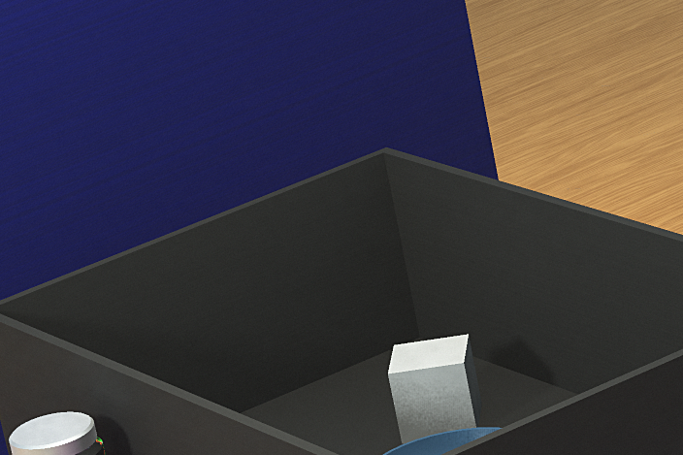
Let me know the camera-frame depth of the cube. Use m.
Approximately 3.25 m.

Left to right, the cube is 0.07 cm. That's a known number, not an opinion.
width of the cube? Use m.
Roughly 0.07 m. The 0.07 cm figure must have the wrong number or unit.

